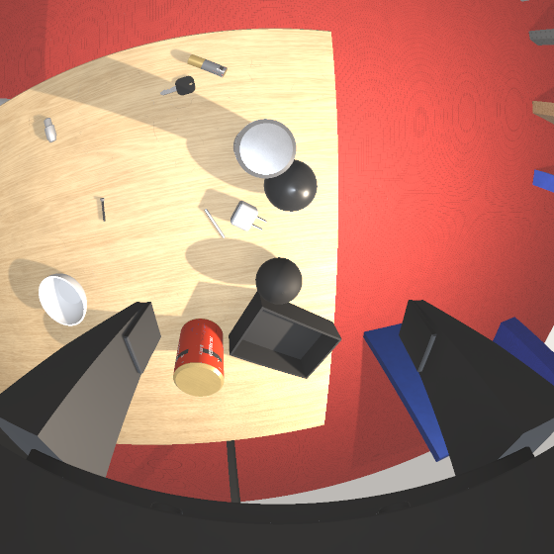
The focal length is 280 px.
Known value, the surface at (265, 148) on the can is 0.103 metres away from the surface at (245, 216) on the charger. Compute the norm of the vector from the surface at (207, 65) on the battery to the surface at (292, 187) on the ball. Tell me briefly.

Straight line: 0.139 metres.

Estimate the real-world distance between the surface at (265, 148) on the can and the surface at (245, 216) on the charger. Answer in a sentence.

It comes to 0.103 metres.

